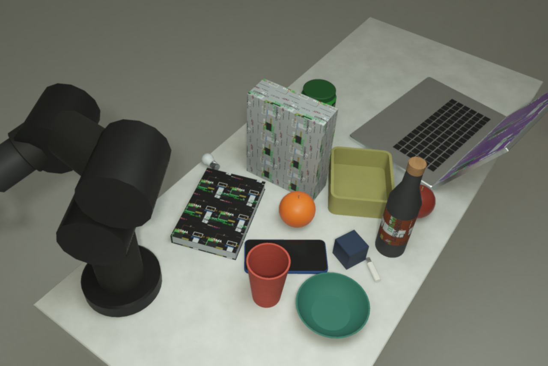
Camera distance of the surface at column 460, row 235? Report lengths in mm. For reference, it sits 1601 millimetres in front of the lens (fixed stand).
That's given as 1601 millimetres.
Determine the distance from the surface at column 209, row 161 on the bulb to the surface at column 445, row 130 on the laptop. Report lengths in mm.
452 millimetres
